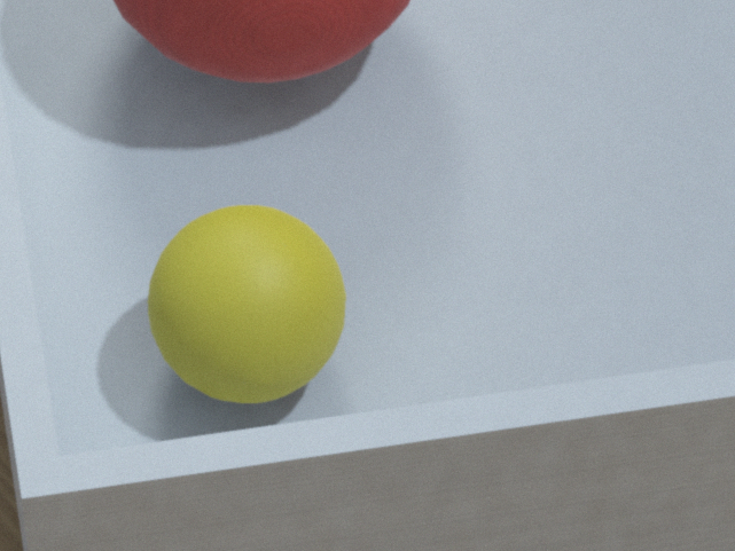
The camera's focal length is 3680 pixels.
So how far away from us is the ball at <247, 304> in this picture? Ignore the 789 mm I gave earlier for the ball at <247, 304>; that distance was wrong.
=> about 717 mm
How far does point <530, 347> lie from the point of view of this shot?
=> about 756 mm
